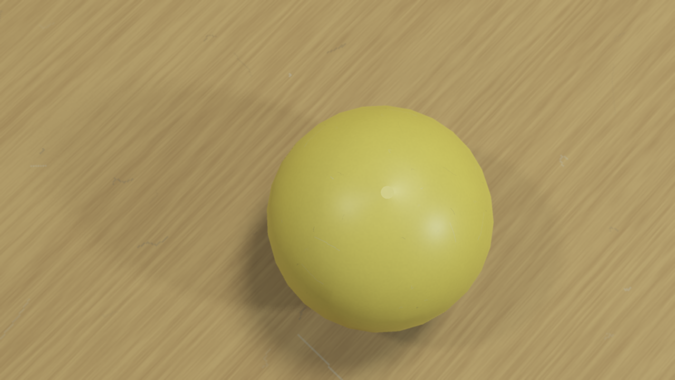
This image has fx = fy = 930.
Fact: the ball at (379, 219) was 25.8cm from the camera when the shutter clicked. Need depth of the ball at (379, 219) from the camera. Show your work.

Distance = 25.8 cm (given)
Answer: 25.8 cm
